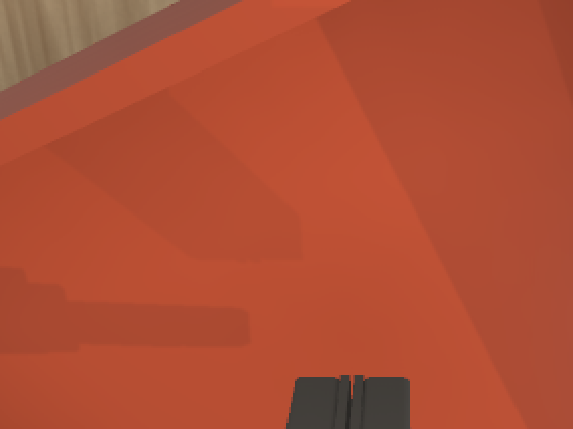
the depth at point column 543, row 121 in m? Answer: Depth: 0.116 m.
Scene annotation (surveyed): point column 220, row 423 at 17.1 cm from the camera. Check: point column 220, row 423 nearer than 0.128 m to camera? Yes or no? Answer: No
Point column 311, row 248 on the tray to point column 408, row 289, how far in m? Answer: It comes to 0.022 m.
